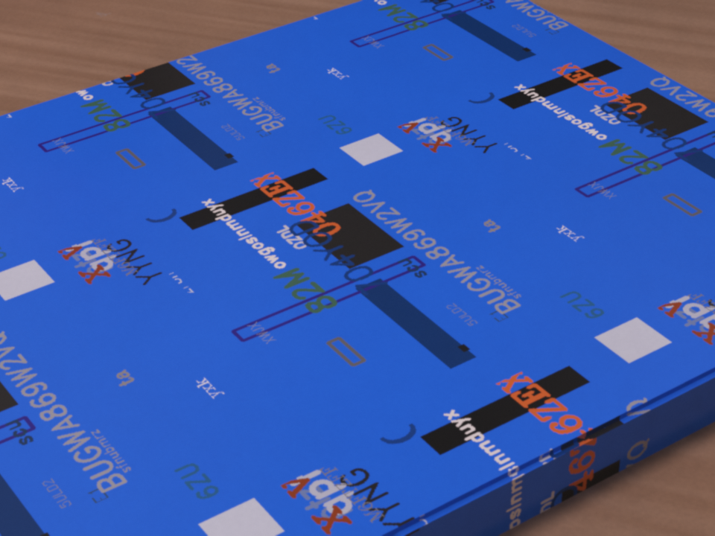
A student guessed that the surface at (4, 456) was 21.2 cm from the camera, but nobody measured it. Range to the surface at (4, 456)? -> About 23.7 cm
